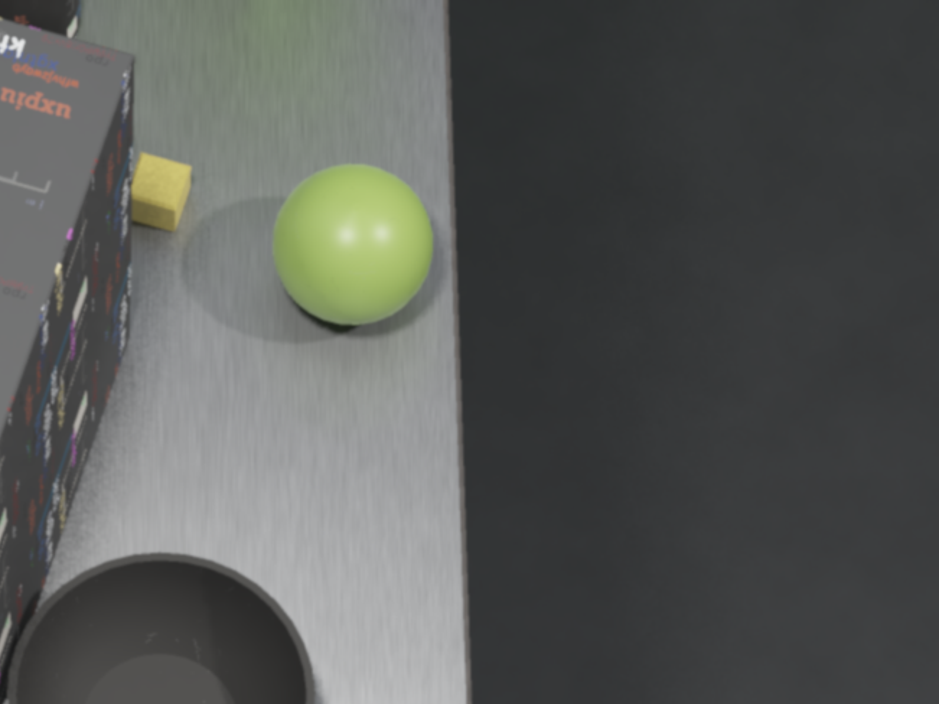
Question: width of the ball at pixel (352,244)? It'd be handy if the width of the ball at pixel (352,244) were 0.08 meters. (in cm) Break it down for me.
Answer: Depth ≈ 159.9 cm
Edge pixels: (273, 244), (431, 244)
Apparent size = 431 − 273 = 158 px
Focal length ≈ 4560 px
True size = depth × apparent size / focal length = 159.9 × 158 / 4560 = 5.5 cm
